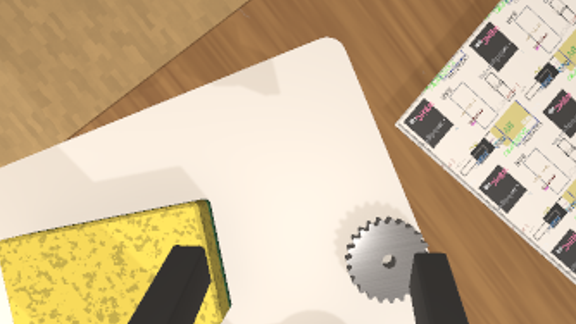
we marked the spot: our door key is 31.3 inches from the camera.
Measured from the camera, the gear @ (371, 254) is 9 inches away.
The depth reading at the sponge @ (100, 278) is 8.9 inches.
